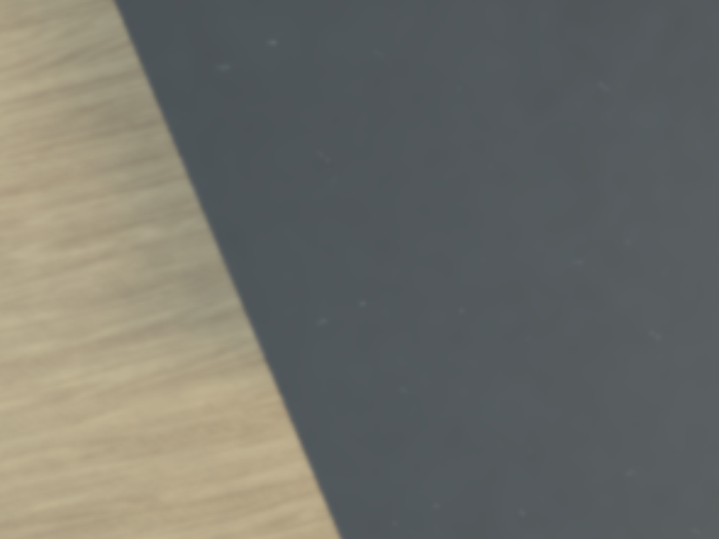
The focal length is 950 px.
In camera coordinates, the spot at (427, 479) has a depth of 60.8 cm.
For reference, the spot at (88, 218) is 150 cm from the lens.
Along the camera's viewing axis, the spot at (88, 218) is 150 cm out.
